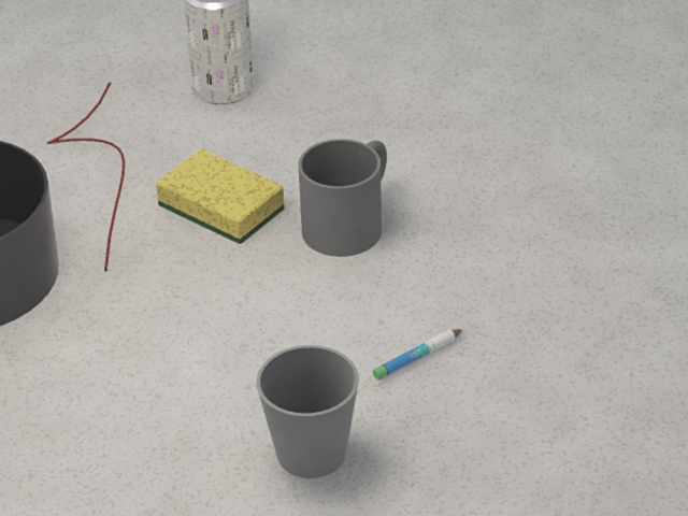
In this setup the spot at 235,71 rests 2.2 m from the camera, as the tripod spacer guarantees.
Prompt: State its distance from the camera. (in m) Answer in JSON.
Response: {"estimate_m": 2.2}

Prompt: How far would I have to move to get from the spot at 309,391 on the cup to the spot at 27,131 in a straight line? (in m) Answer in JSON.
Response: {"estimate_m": 0.62}

